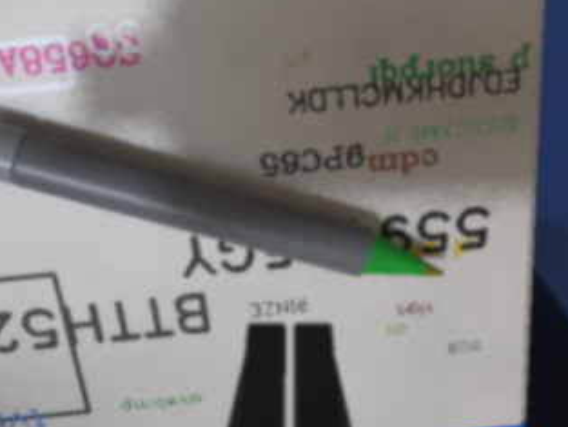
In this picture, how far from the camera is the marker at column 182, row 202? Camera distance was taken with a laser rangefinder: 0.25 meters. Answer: Depth: 0.25 meters.
